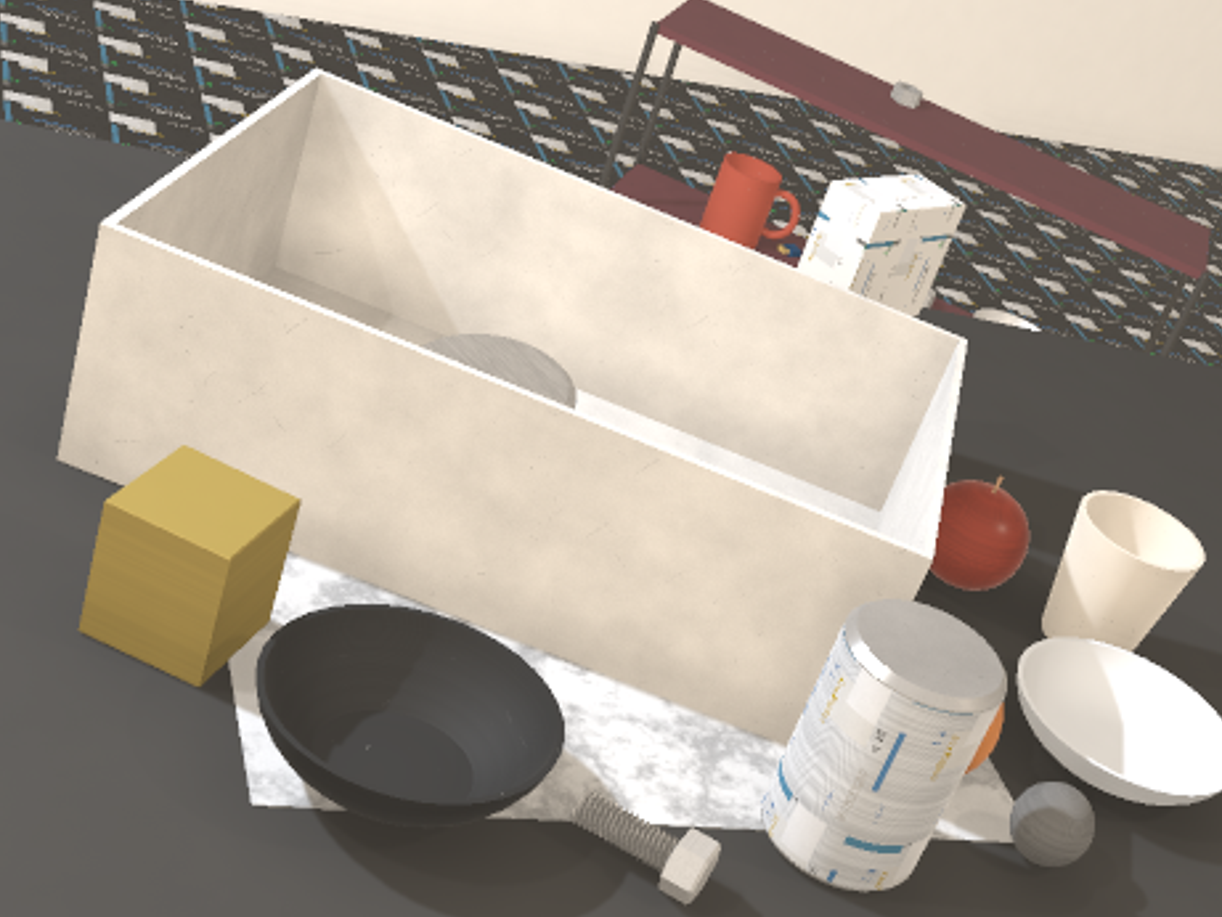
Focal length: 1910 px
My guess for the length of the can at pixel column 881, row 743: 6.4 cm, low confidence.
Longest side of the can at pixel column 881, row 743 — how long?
12.6 cm
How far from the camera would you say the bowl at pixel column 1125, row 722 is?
102.6 cm
